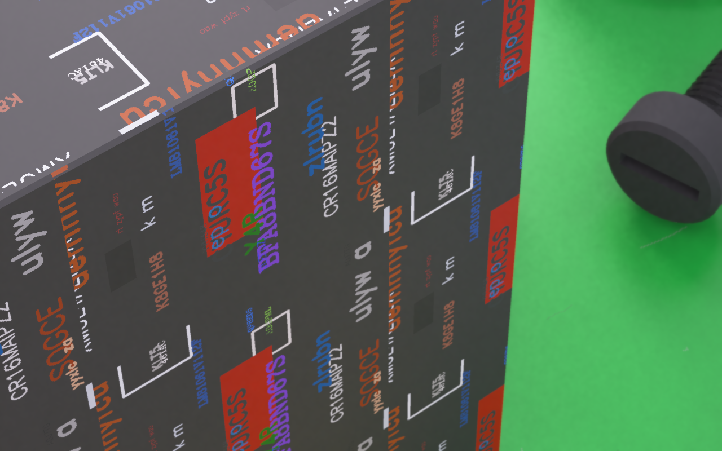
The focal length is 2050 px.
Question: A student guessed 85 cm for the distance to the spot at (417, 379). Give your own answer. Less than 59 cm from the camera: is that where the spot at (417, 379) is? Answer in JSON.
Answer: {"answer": true}

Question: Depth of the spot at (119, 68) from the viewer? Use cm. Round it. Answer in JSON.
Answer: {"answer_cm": 35}

